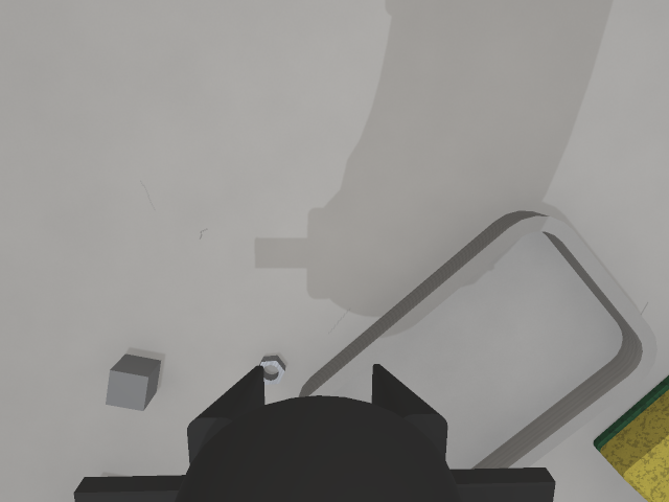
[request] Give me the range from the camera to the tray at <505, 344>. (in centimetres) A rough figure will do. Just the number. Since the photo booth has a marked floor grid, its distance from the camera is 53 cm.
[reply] 53
